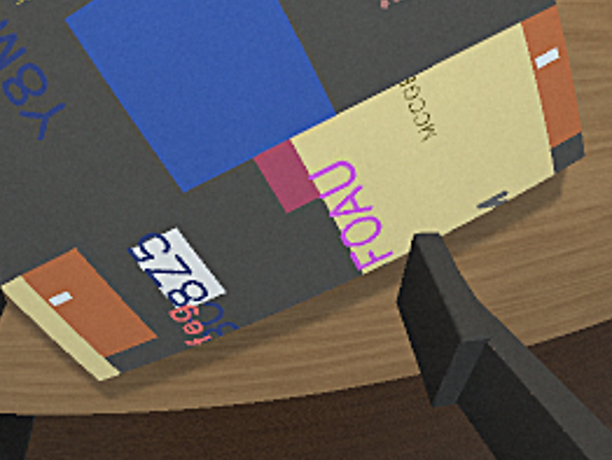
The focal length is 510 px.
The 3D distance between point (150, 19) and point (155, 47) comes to 0.8 cm.
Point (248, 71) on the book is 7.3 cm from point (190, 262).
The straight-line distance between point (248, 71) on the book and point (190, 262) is 7.3 cm.
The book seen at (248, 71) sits 14.1 cm from the camera.
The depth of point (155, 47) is 13.2 cm.
